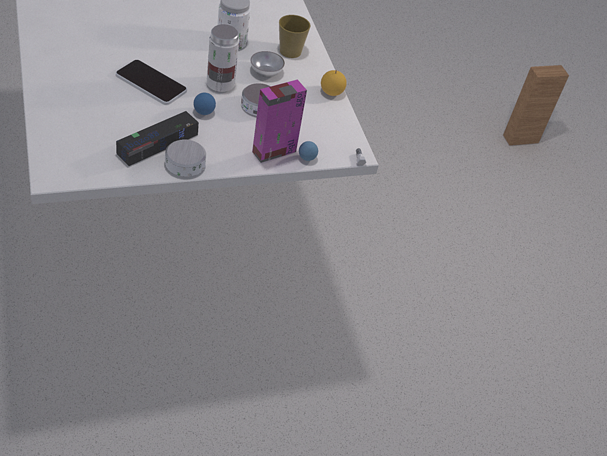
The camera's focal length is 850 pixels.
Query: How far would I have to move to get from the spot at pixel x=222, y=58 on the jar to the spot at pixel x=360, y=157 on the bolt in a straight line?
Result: Roughly 0.38 m.
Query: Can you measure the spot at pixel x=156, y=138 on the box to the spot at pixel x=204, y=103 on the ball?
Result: approx 0.15 m
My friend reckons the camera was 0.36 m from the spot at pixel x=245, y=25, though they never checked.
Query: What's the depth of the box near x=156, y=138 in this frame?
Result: Roughly 1.78 m from the viewpoint.
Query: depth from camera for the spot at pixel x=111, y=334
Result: The camera is 2.36 m from the spot at pixel x=111, y=334.
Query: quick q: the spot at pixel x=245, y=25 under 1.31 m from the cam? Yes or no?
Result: No
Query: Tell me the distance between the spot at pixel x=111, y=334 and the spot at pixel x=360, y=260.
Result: That's roughly 0.8 m.
